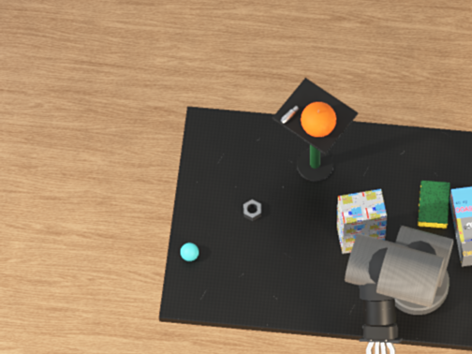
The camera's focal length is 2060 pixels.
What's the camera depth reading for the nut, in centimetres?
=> 463 cm
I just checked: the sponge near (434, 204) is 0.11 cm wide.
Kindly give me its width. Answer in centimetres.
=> Roughly 6 cm. The 0.11 cm figure must have the wrong number or unit.
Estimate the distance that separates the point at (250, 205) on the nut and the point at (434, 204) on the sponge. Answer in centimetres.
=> 41 cm
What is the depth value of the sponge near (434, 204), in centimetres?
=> 461 cm
